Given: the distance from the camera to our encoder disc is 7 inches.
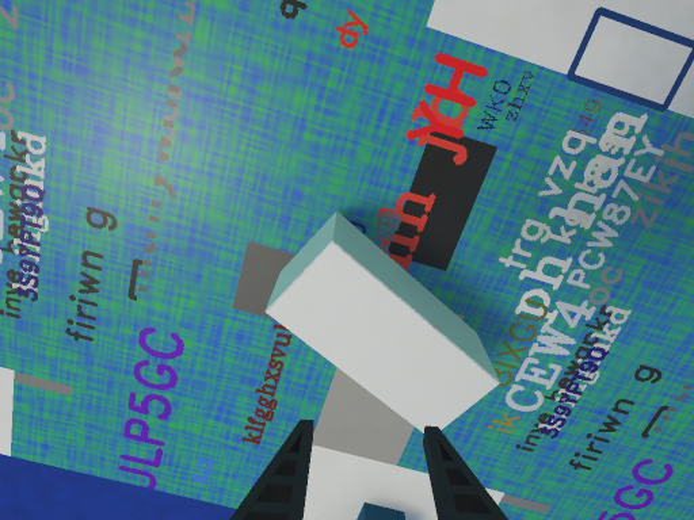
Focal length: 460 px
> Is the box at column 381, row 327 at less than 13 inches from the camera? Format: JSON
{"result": true}
